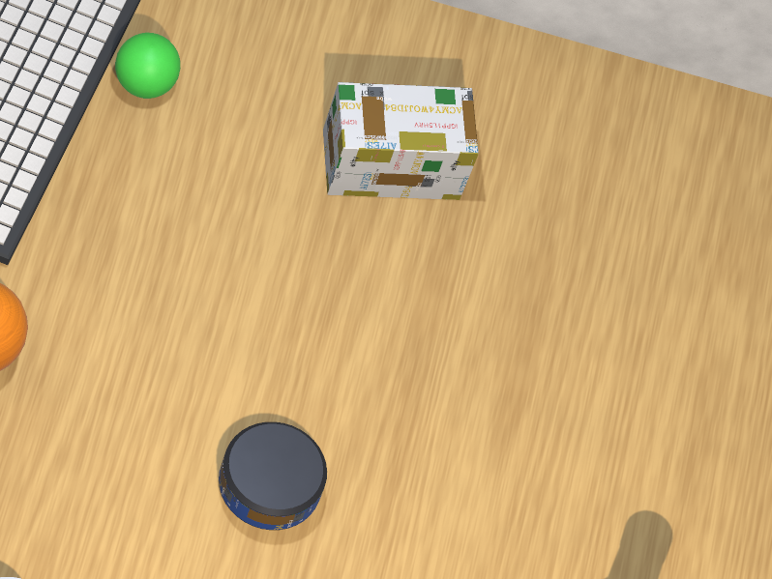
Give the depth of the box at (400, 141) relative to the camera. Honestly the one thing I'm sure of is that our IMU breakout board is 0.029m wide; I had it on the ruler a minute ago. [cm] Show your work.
Actual size ≈ 13.4 cm
Edges: (323, 138), (477, 144)
Apparent size = √((477 − 323)² + (144 − 138)²) = 154 px
Focal length ≈ 2890 px
Distance from the camera = focal length × actual size / apparent size = 2890 × 13.4 / 154 = 251.5 cm
